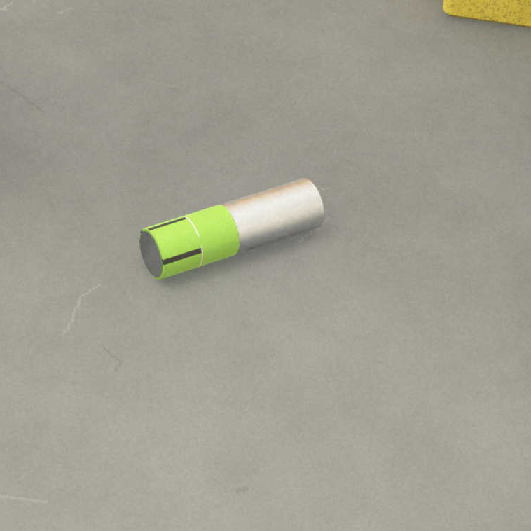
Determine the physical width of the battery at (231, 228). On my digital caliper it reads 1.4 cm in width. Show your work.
Physical span: about 1.4 cm (from the question)
No estimate is needed, so the answer is 1.4 cm.
